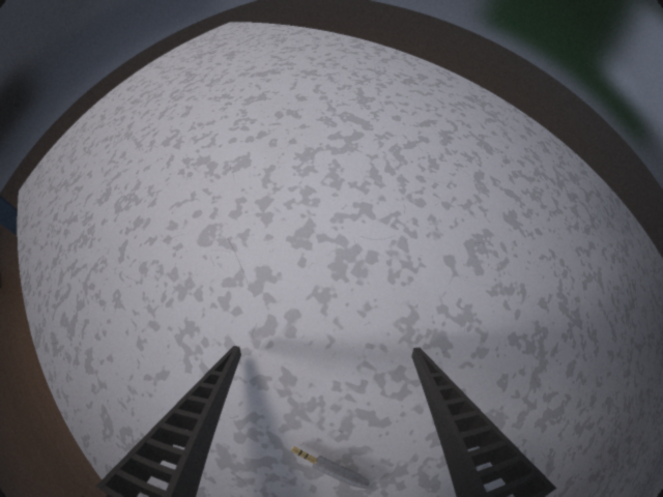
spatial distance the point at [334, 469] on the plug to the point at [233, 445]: 2.2 in
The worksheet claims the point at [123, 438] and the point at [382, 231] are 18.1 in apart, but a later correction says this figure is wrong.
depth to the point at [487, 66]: 69.4 in
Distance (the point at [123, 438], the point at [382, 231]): 8.8 in
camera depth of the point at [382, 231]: 6.1 in
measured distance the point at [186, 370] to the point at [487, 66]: 118.5 in
